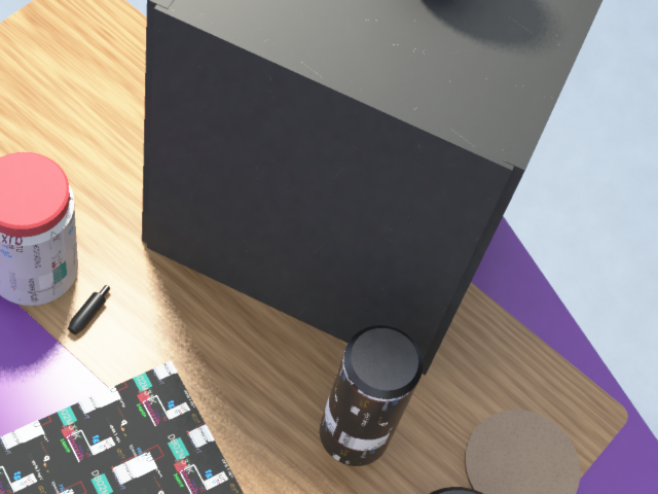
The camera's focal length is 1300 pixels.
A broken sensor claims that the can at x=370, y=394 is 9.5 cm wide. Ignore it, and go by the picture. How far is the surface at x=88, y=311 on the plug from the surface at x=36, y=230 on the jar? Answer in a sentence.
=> The vector from the surface at x=88, y=311 on the plug to the surface at x=36, y=230 on the jar has a length of 10.5 cm.
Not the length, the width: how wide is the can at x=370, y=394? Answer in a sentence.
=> The true width of the can at x=370, y=394 is 5 cm.
